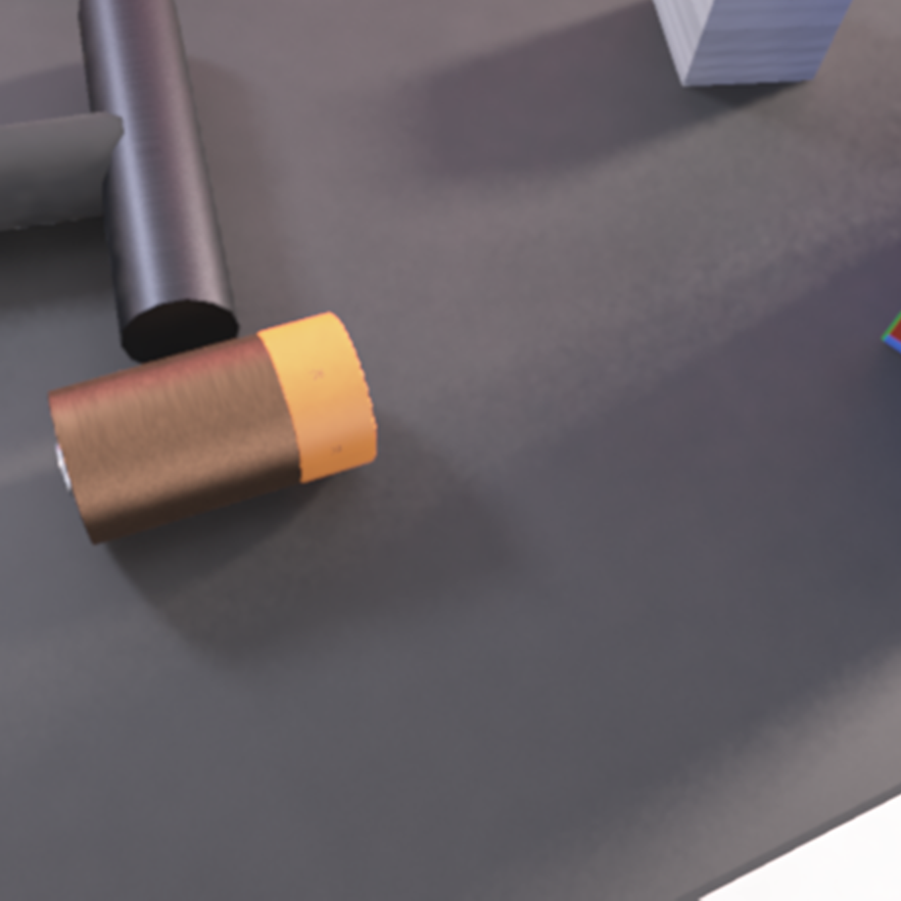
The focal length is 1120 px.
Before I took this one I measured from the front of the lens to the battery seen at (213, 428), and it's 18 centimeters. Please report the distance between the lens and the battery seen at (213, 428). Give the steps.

Depth = 18.0 cm (as stated)
Answer: 18.0 cm
